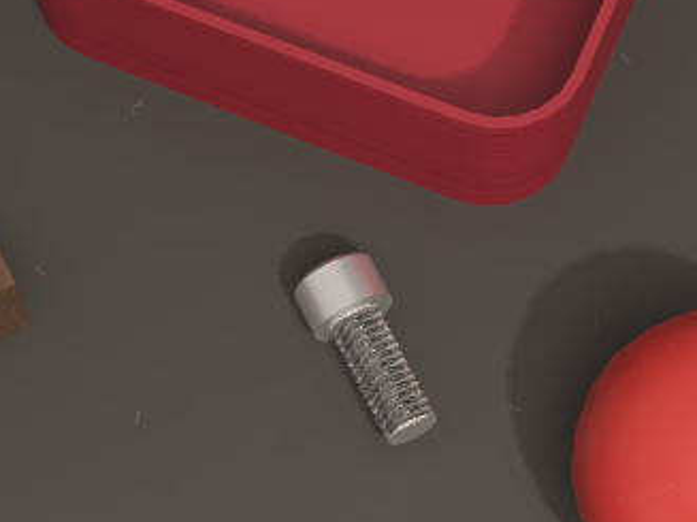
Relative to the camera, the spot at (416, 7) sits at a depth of 694 millimeters.
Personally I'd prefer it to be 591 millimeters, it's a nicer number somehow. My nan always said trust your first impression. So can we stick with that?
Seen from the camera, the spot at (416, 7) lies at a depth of 694 millimeters.
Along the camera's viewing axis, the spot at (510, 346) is 655 millimeters out.
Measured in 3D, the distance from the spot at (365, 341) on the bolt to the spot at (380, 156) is 62 millimeters.
